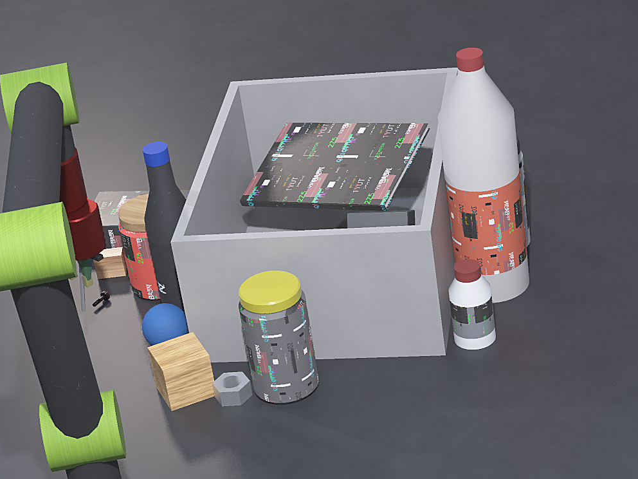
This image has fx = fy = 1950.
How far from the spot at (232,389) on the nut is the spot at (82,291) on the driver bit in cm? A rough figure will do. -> 22
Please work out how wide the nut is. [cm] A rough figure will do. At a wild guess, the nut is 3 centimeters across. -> 4
